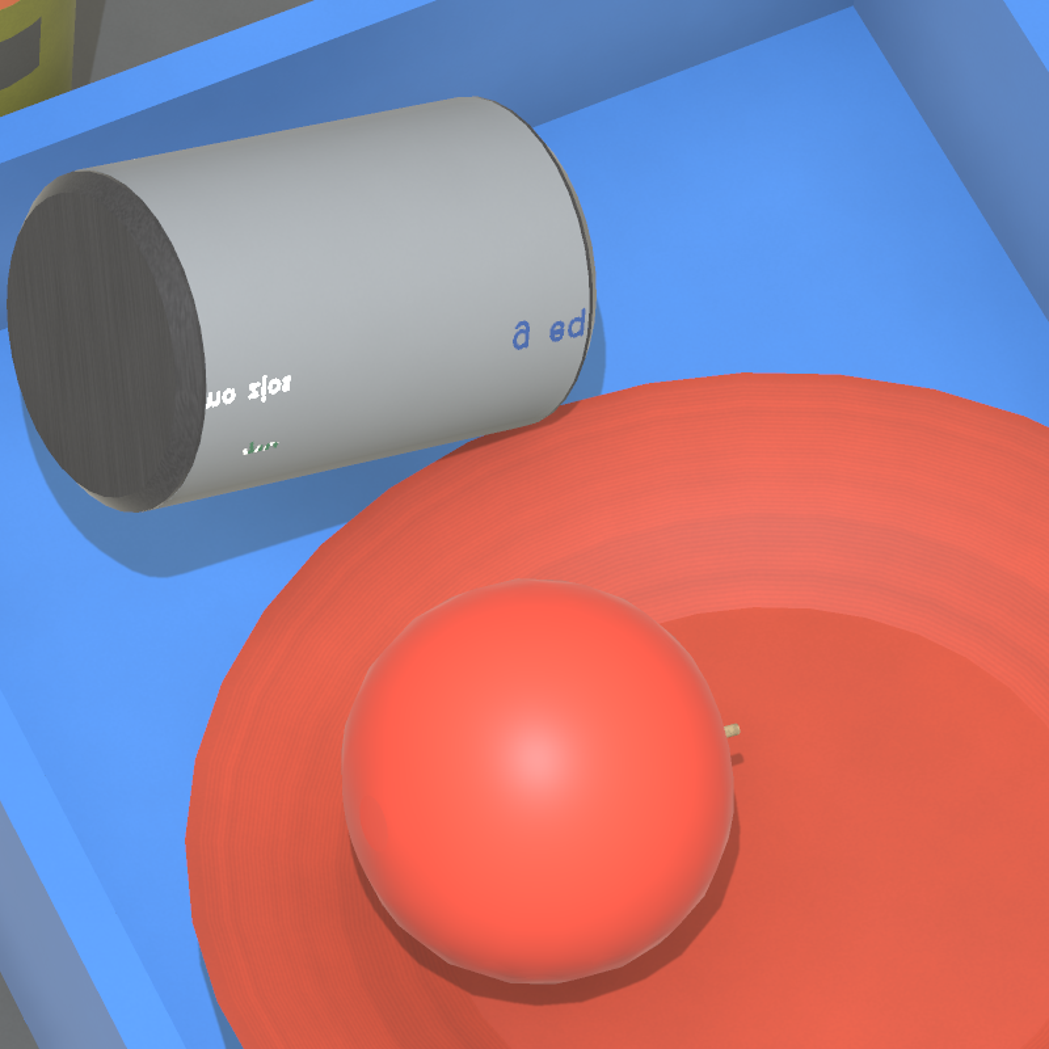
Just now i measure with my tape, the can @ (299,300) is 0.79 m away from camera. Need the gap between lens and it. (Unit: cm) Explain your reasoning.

Depth ≈ 79.0 cm (as stated)
So the depth is 79.0 cm.
